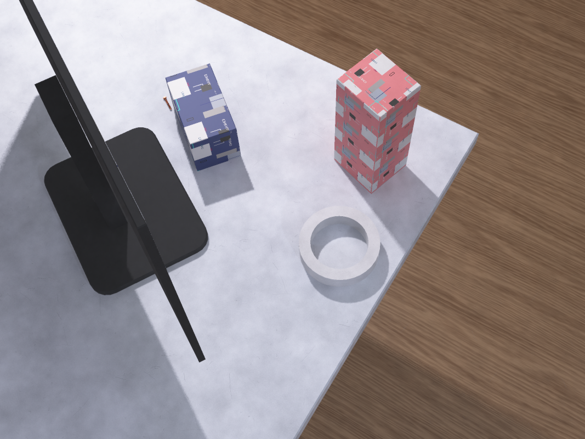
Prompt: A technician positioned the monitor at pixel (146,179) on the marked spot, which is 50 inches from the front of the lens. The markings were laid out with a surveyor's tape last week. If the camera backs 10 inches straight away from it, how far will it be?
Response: 60 inches

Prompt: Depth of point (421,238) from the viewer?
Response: 83.6 inches

